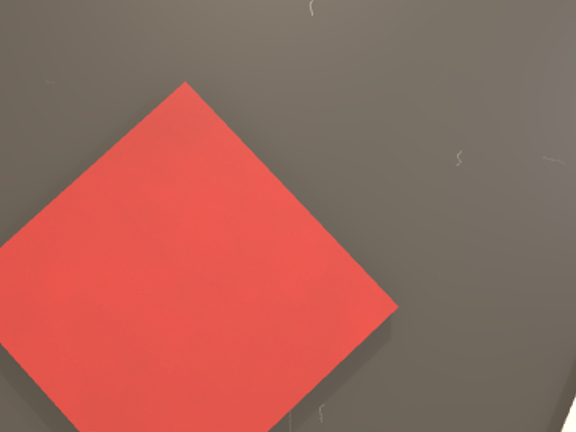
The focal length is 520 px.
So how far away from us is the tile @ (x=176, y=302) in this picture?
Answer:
15.8 centimetres.
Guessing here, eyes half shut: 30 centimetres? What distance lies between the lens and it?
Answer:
15.8 centimetres.
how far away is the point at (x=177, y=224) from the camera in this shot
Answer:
16.2 centimetres.
